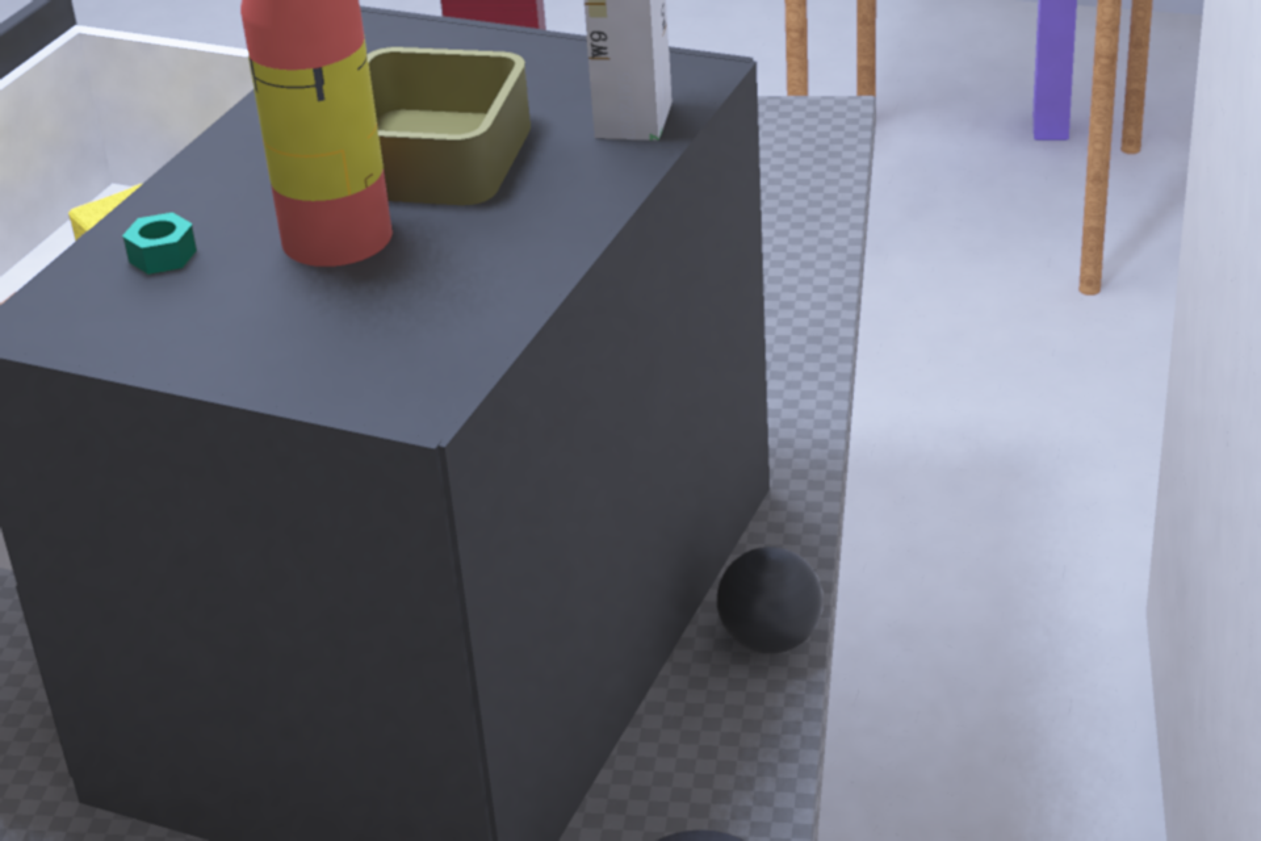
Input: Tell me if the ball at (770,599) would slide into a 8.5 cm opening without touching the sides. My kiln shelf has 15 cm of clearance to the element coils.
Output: Yes
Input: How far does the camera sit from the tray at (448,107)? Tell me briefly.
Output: Estimated at 130.5 cm.
